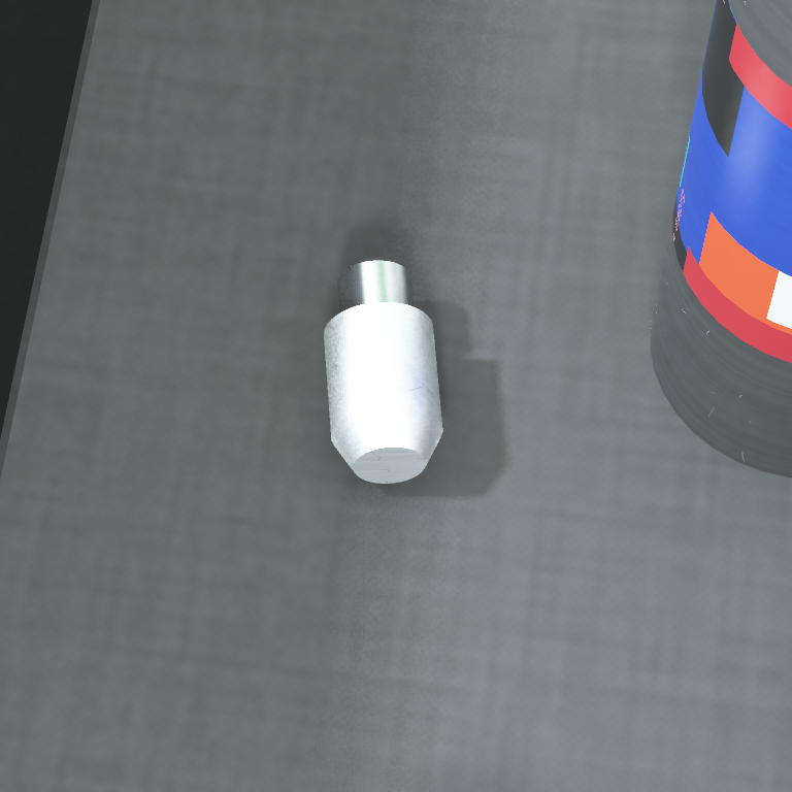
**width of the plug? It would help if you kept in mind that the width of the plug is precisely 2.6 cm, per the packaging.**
2.6 cm.

